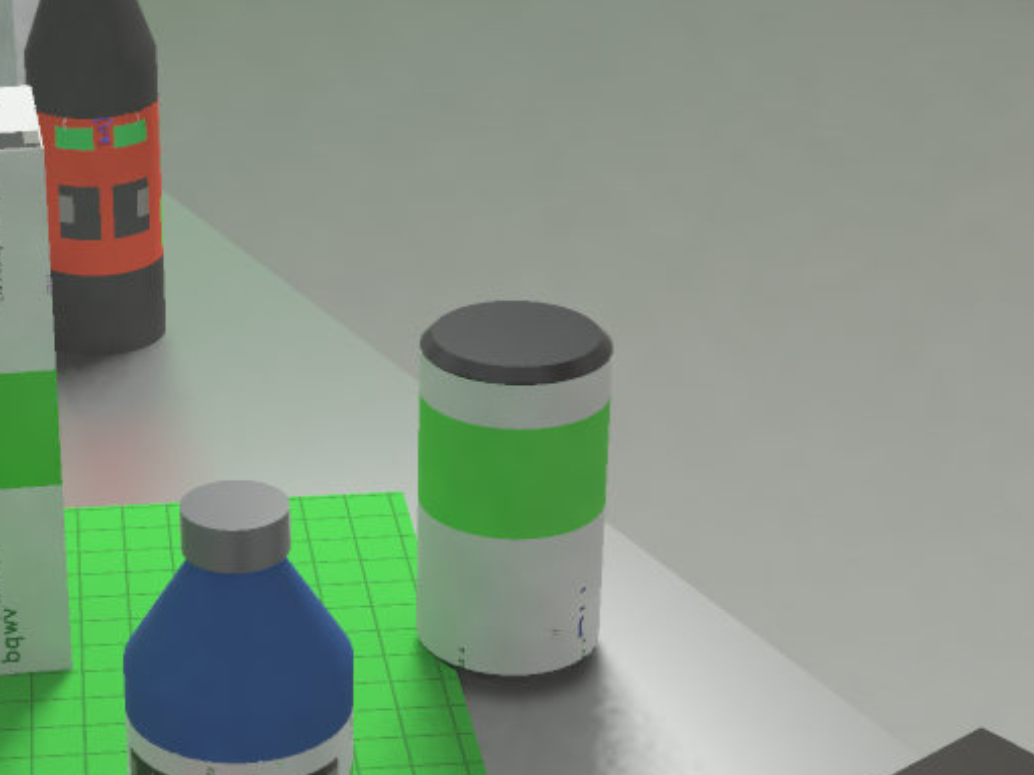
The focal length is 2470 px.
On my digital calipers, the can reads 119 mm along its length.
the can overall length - 119 mm
